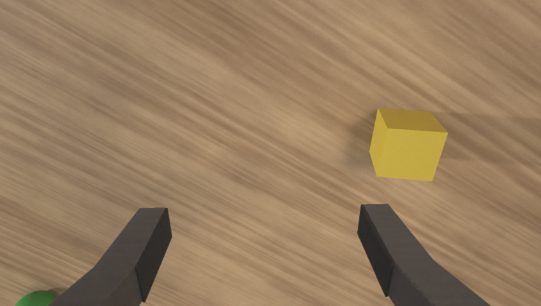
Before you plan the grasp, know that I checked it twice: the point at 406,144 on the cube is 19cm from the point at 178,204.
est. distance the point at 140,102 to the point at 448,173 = 22.9cm
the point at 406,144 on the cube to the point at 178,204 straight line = 19cm
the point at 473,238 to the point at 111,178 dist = 30.1cm
